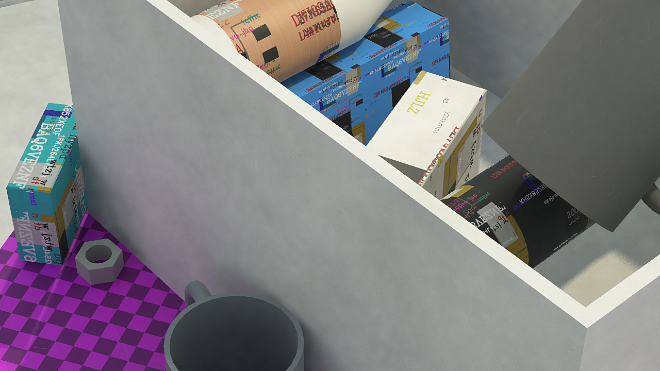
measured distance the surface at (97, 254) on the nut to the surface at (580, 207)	14 inches.
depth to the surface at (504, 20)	39 inches.
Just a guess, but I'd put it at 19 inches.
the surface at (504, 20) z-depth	39 inches.
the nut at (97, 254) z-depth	36 inches.
